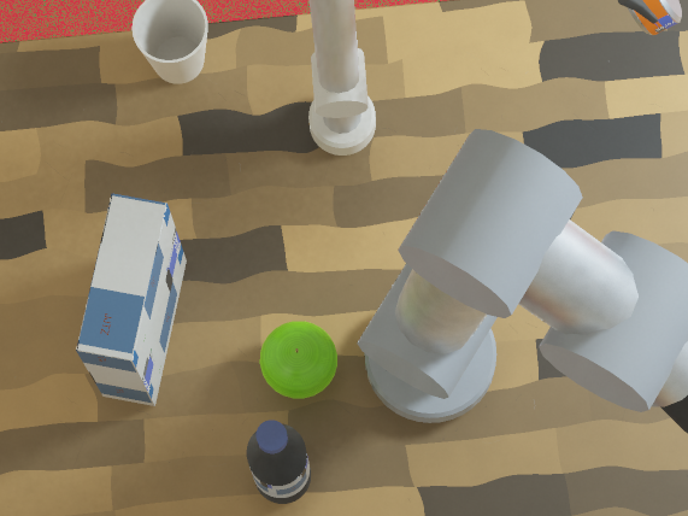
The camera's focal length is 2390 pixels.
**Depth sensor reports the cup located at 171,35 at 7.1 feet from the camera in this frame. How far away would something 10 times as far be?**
71 feet

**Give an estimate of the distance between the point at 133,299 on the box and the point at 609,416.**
1.4 feet

